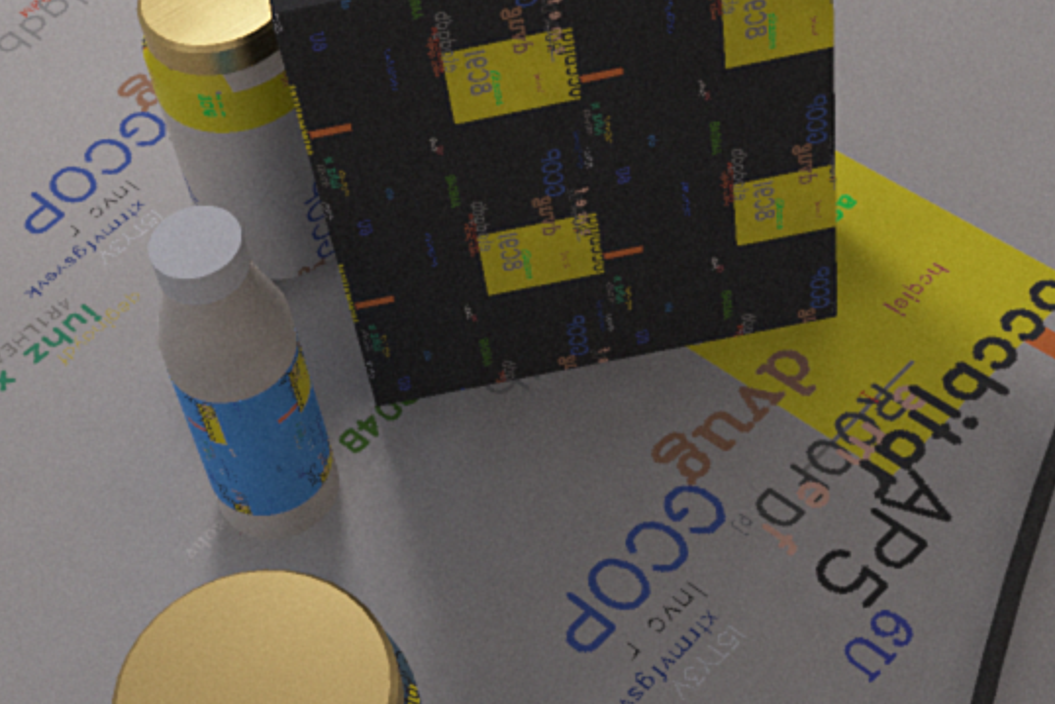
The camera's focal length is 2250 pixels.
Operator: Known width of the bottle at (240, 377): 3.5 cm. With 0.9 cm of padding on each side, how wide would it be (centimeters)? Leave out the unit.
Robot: 5.3
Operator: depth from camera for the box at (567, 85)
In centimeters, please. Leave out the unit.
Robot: 56.7
